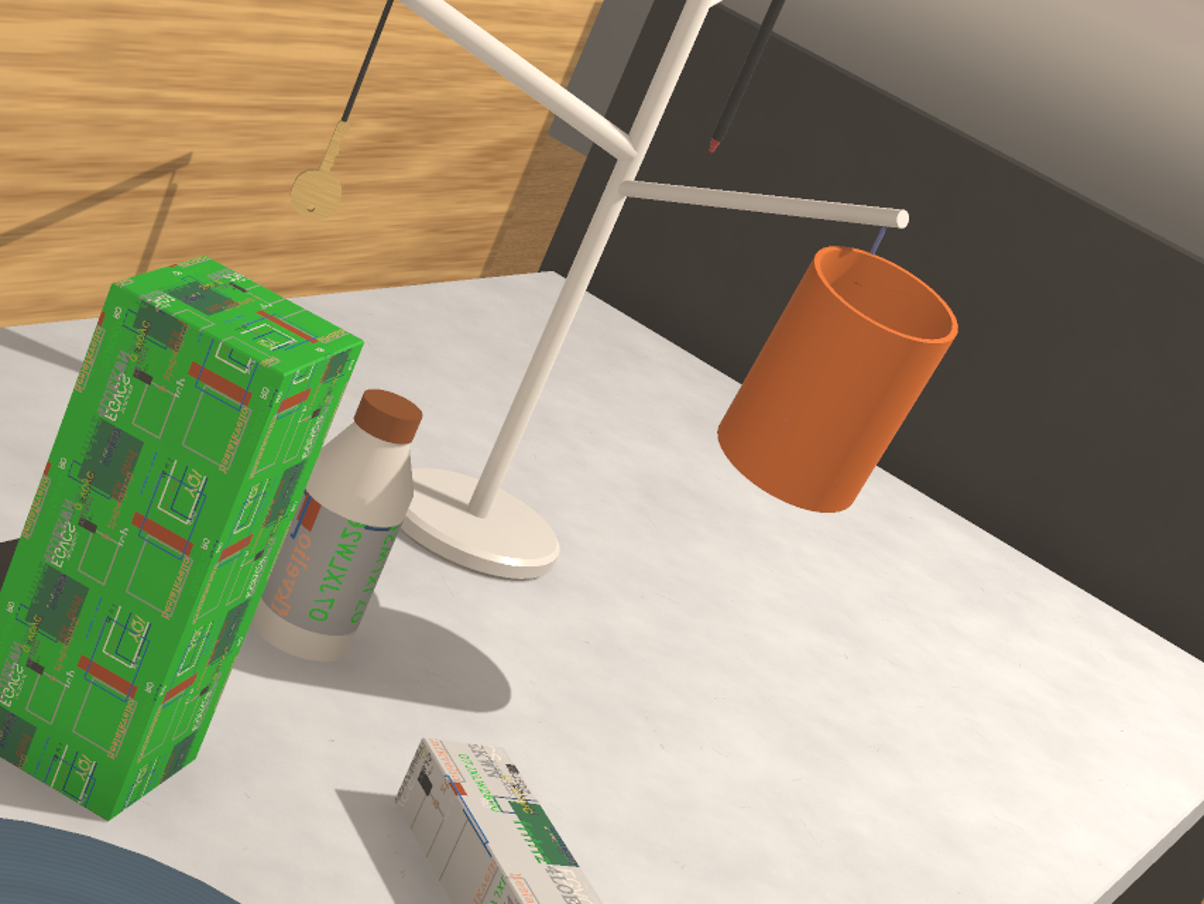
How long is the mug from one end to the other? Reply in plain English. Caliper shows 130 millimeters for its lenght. The true length of the mug, not its pixel size, is 130 millimeters.
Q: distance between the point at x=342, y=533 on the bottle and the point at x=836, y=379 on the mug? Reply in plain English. As the crow flies, the point at x=342, y=533 on the bottle to the point at x=836, y=379 on the mug is 247 millimeters.
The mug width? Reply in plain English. Edge to edge, the mug spans 75 millimeters.
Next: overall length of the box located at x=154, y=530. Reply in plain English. The true length of the box located at x=154, y=530, not its pixel size, is 223 millimeters.
